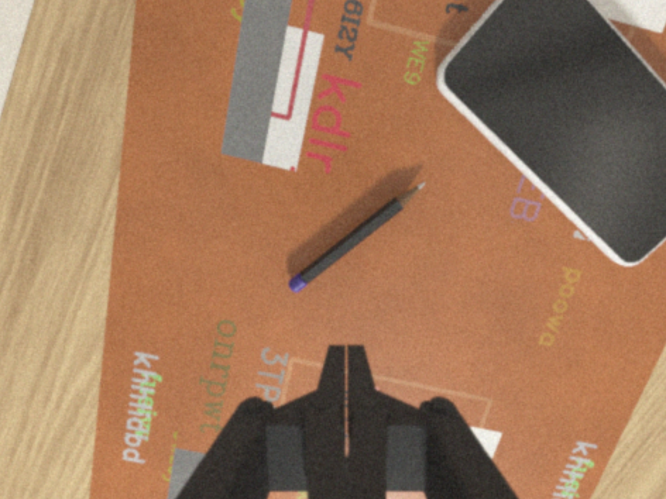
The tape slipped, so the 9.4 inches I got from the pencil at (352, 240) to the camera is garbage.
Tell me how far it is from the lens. 8.2 inches
